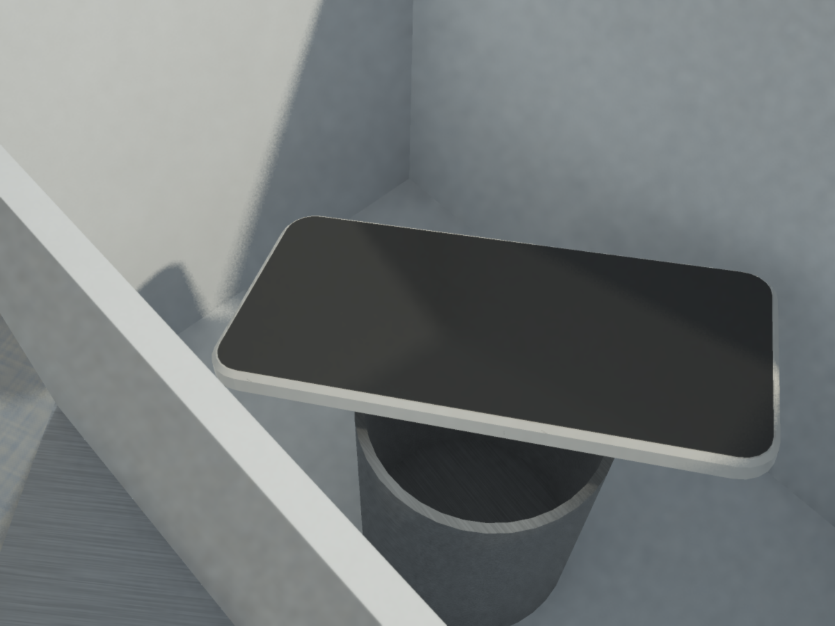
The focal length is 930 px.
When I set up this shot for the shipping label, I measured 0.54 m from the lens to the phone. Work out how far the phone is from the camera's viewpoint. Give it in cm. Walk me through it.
Distance from the camera ≈ 54.0 cm (your figure)
There's nothing to calculate: the depth is 54.0 cm.
